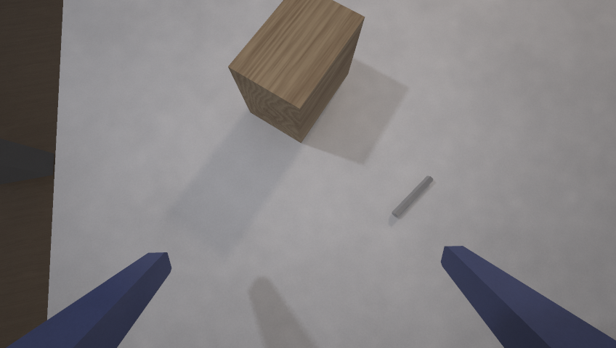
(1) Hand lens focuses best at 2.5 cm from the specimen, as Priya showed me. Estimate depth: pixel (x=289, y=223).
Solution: 12.7 cm
